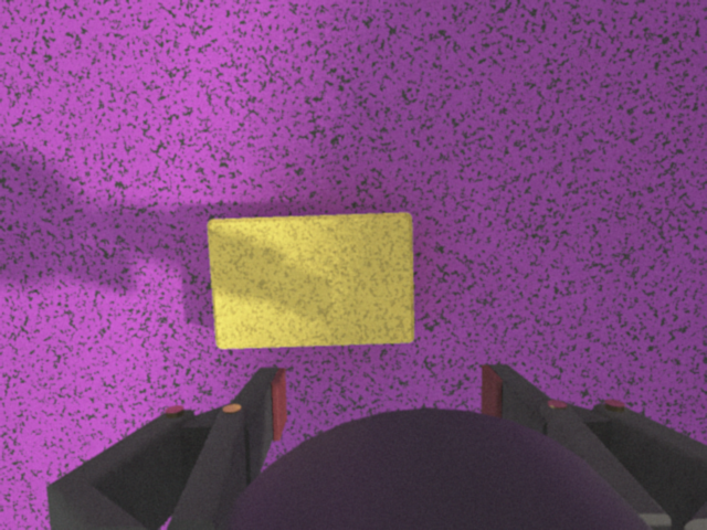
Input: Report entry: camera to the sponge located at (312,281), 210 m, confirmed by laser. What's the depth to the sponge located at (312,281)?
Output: Roughly 213 millimetres. The 210 m figure must have the wrong number or unit.
